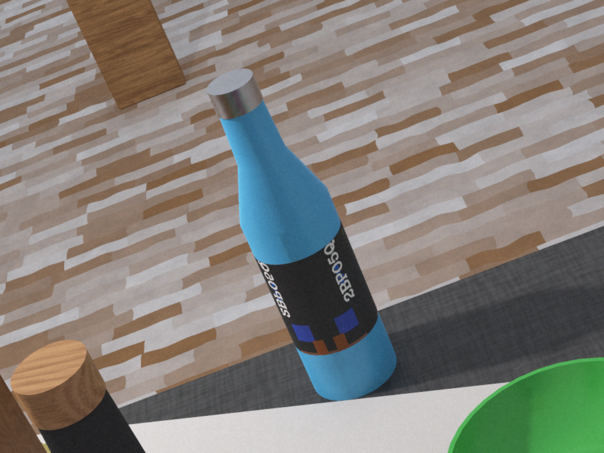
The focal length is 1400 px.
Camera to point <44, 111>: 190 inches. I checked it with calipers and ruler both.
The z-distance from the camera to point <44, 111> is 190 inches.
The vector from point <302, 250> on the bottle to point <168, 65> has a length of 137 inches.
